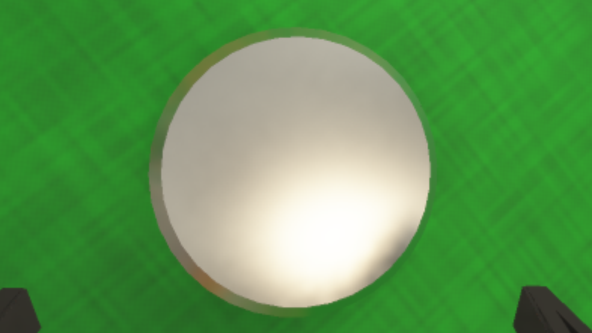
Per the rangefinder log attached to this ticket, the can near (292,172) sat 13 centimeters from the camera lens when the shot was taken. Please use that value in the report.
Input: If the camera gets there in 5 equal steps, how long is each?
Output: 2.6 centimeters
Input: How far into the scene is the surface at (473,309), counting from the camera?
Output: 17.3 centimeters
